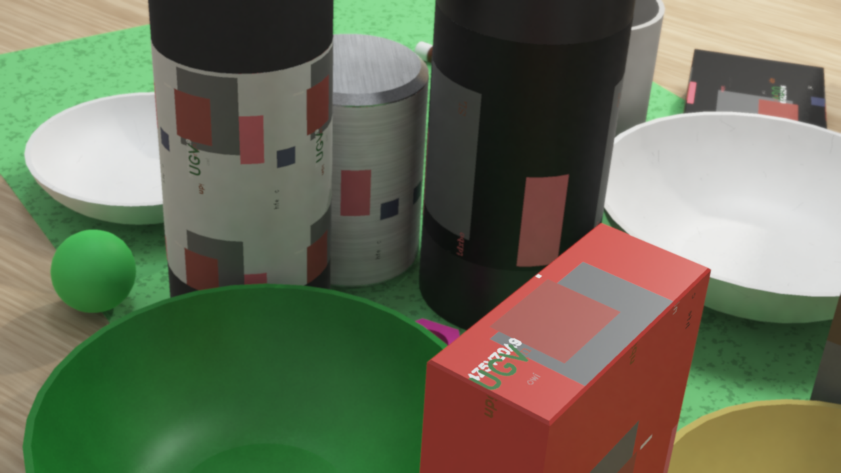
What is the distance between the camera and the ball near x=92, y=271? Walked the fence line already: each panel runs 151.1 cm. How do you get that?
Physical span ≈ 3.9 cm
Edge pixels: (50, 271), (135, 271)
Span in pixels = 135 - 50 = 85 px
Focal length ≈ 1250 px
Distance from the camera = focal length * physical span / span in pixels = 1250 * 3.9 / 85 = 57.4 cm
